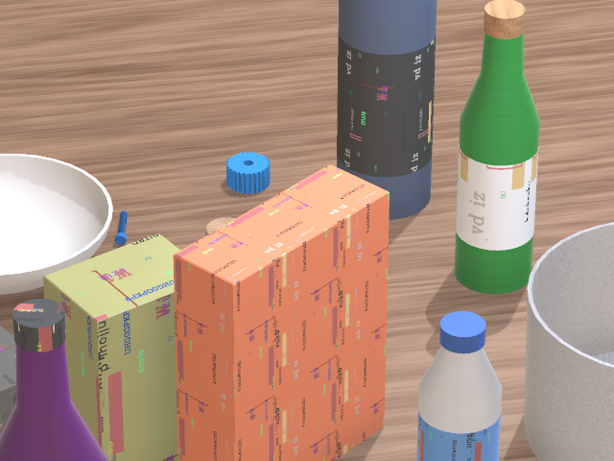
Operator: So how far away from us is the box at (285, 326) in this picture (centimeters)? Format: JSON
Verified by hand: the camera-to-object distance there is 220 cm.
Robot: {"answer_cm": 220}
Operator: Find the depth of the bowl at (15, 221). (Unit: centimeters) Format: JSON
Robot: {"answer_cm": 260}
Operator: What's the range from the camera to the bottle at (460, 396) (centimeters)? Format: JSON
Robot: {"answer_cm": 215}
